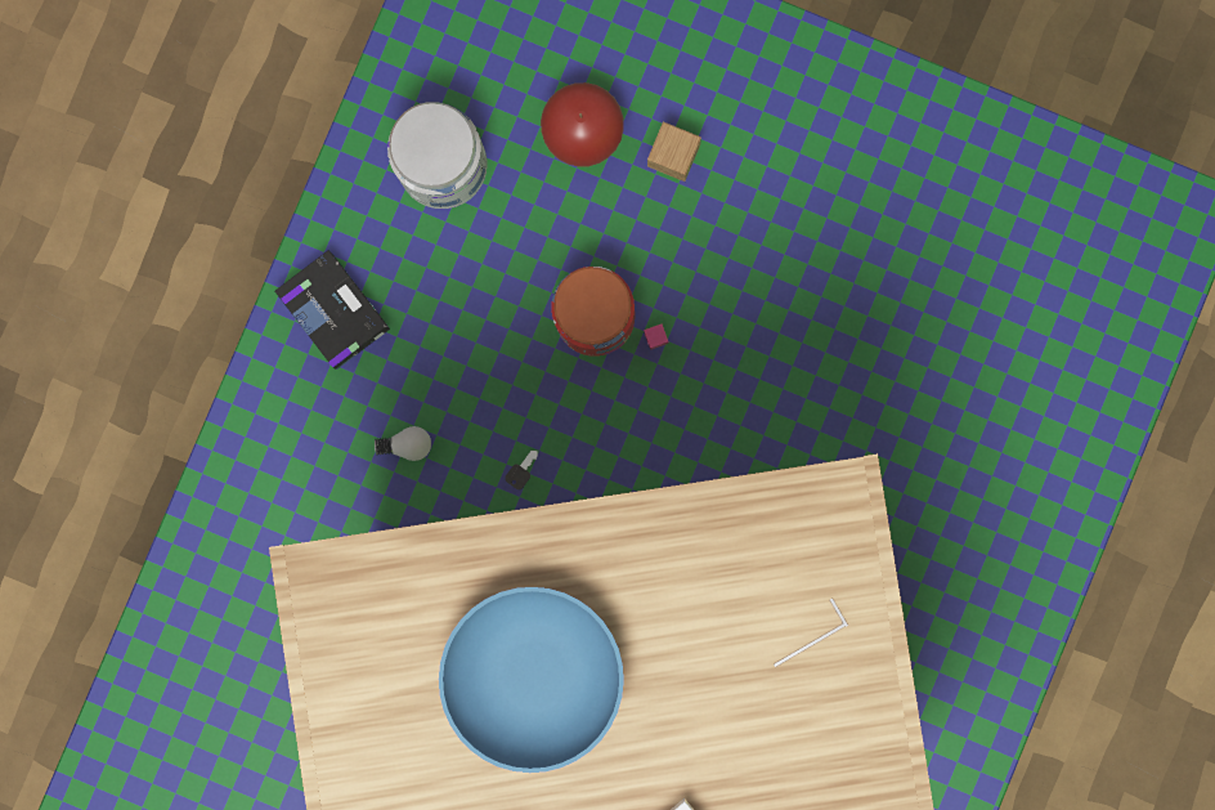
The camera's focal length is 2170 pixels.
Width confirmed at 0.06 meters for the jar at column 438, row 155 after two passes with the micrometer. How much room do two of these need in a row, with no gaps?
0.12 meters
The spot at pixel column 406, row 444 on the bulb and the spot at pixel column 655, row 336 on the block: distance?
0.19 meters
